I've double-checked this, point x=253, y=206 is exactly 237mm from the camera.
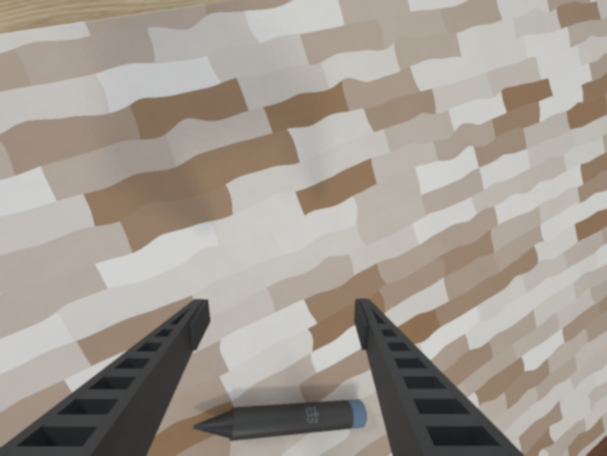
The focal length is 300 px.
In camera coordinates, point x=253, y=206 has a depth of 237mm.
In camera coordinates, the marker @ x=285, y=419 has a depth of 234mm.
